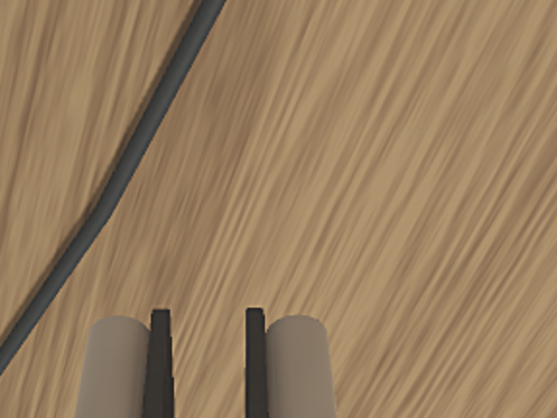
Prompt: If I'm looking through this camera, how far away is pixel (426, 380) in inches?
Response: 9.9

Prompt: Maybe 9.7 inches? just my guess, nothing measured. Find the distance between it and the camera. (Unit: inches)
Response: 9.9

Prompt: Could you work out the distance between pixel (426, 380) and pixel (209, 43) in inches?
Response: 4.1

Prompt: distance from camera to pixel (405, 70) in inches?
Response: 7.8

